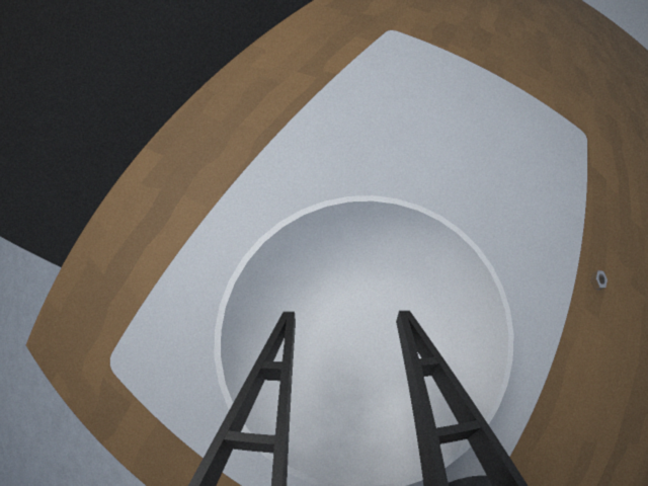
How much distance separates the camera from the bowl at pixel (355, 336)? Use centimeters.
14.9
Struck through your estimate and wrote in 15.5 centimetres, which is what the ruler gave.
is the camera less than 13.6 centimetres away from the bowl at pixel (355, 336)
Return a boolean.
False
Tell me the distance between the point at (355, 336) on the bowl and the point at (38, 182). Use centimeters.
53.6
